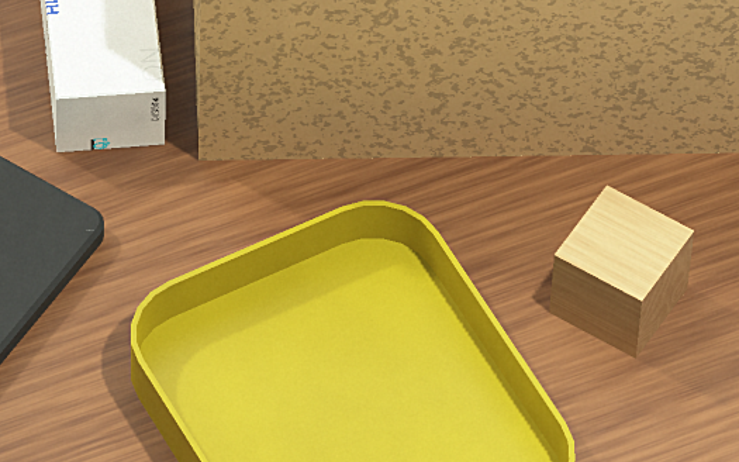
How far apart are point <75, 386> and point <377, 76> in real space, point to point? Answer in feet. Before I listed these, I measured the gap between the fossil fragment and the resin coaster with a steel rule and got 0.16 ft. Around 0.6 ft.
